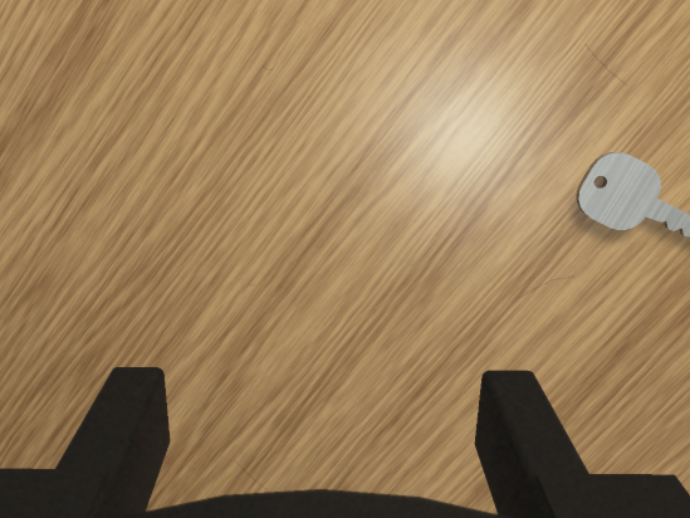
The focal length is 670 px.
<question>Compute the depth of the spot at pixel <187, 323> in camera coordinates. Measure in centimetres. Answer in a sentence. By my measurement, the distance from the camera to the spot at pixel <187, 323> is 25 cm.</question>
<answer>The answer is 25 cm.</answer>
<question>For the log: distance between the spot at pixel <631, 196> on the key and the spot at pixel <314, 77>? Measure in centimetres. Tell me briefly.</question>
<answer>Straight line: 11.1 cm.</answer>
